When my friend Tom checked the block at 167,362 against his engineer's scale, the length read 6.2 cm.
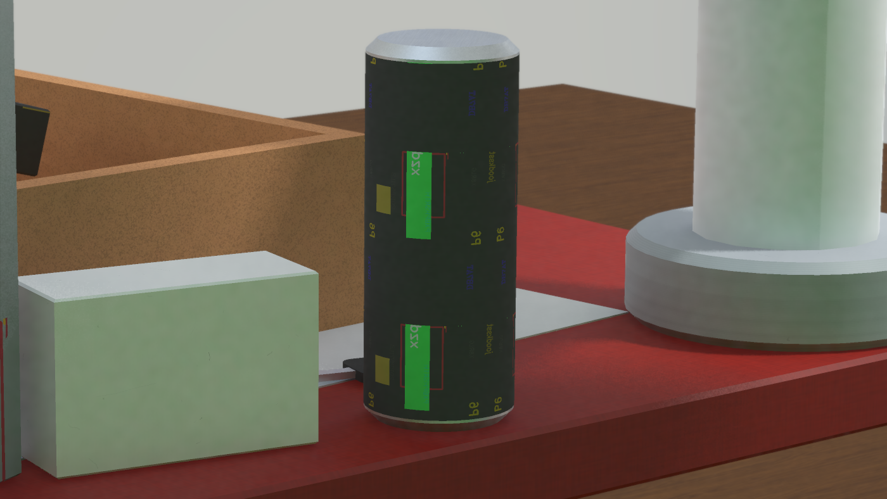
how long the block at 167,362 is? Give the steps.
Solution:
Physical span ≈ 6.2 cm (given)
So the length is 6.2 cm.
